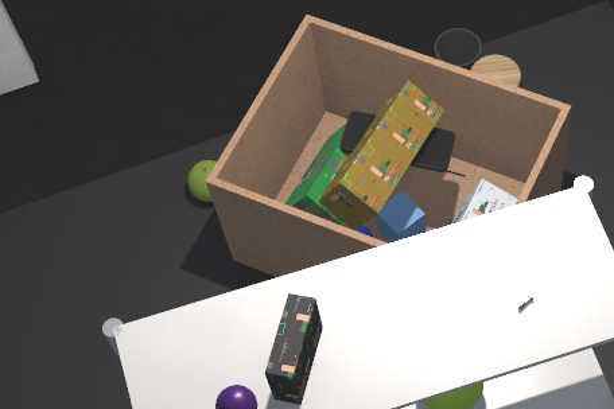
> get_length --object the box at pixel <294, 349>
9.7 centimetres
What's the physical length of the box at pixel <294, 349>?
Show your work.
Real size ≈ 9.7 cm (as stated)
No estimate is needed, so the answer is 9.7 cm.
